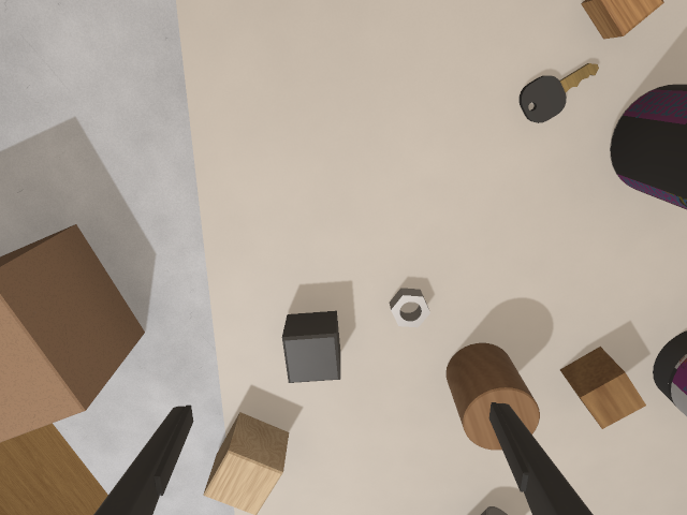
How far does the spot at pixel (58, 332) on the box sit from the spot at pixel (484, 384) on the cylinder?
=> Somewhere around 20.8 centimetres.
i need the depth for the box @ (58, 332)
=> Approximately 22.1 centimetres.
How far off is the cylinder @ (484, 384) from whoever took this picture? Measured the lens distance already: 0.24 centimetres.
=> About 25.2 centimetres, going by the photo. Is 0.24 centimetres a typo?
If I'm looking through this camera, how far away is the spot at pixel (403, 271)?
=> The camera is 27.2 centimetres from the spot at pixel (403, 271).
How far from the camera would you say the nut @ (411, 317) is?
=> I'd say 27.6 centimetres.
